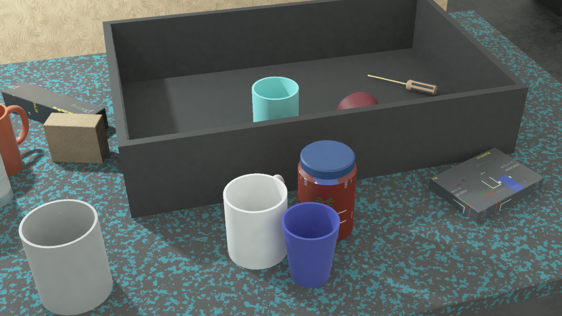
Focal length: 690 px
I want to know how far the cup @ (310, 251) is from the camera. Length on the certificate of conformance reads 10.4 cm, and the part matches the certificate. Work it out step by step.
Physical span ≈ 10.4 cm (your figure)
Edge pixels: (298, 284), (314, 202)
Apparent span = √((314 − 298)² + (284 − 202)²) = 84 px
Depth = focal length × physical span ÷ apparent span = 690 × 10.4 ÷ 84 = 85.4 cm
